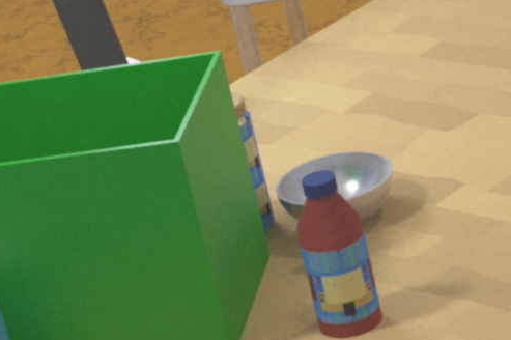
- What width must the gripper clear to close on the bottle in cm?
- 6 cm
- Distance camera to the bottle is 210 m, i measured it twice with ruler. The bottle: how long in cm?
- 15 cm
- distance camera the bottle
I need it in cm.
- Roughly 212 cm. The 210 m figure must have the wrong number or unit.
